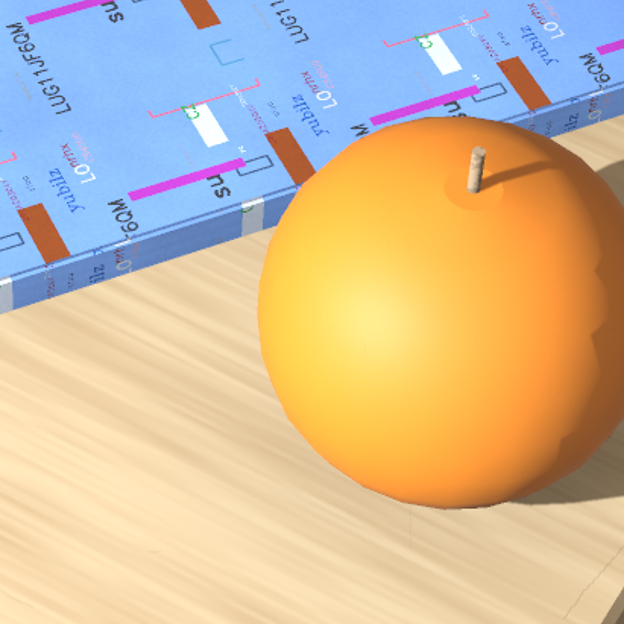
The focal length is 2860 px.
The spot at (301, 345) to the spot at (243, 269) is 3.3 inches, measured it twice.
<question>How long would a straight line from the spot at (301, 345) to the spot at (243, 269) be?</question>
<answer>3.3 inches</answer>
